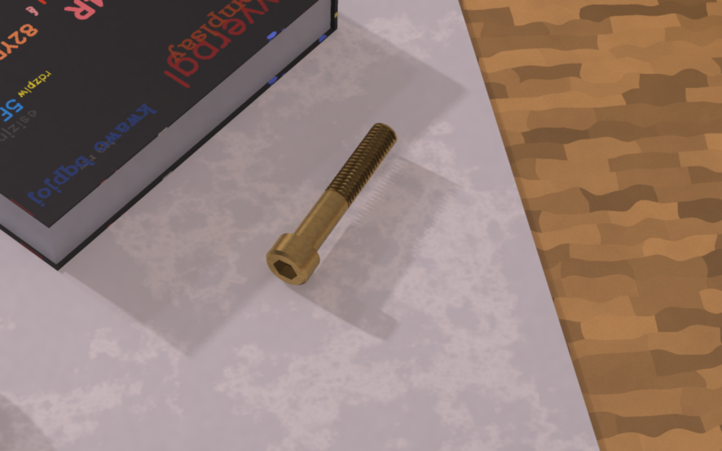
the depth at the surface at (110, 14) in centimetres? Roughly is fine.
roughly 67 cm
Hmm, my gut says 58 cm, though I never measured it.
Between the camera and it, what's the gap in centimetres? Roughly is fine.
roughly 67 cm
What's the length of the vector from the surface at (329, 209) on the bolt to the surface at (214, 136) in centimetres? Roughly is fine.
roughly 7 cm
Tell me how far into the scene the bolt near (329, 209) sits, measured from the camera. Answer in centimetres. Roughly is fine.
roughly 62 cm
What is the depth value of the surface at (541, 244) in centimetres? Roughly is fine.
roughly 64 cm
